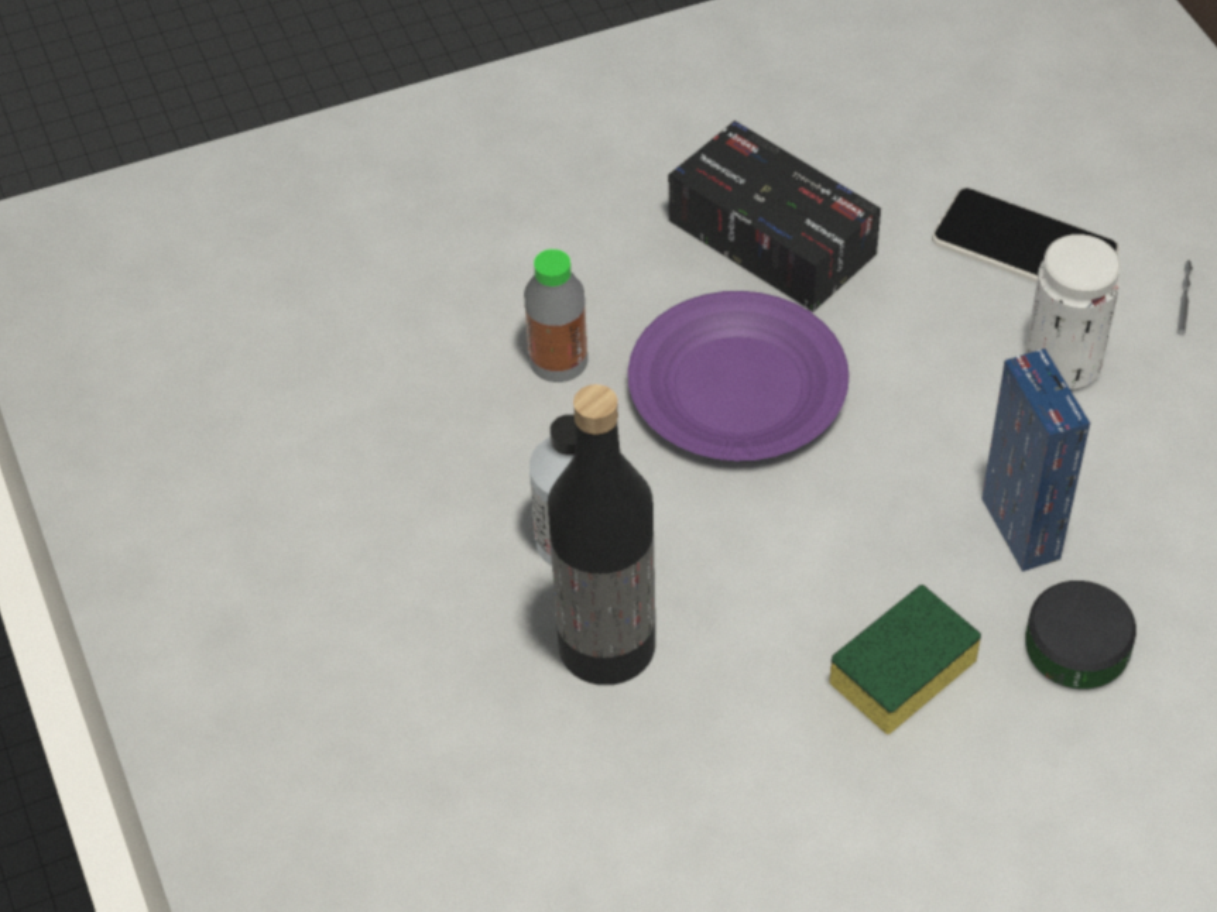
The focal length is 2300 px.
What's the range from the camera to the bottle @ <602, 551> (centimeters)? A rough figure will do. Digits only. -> 164
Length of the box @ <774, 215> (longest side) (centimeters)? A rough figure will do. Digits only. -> 18
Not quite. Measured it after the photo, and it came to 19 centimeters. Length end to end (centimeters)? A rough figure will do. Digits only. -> 19
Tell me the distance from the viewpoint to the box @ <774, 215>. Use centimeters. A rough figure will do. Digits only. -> 208
